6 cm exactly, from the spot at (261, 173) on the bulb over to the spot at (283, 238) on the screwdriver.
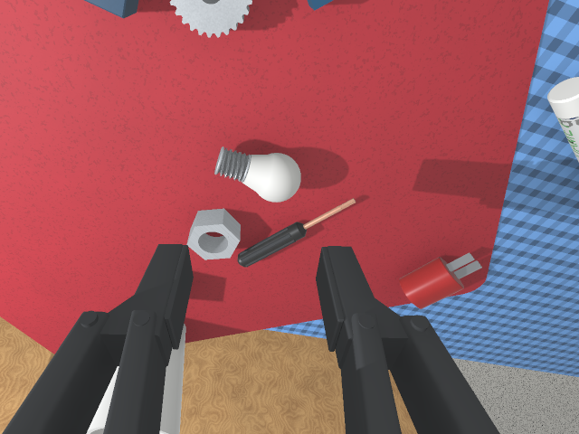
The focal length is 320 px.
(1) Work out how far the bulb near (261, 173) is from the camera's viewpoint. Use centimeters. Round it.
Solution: Roughly 16 cm.
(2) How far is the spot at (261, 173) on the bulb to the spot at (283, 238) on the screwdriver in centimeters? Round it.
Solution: 6 cm.
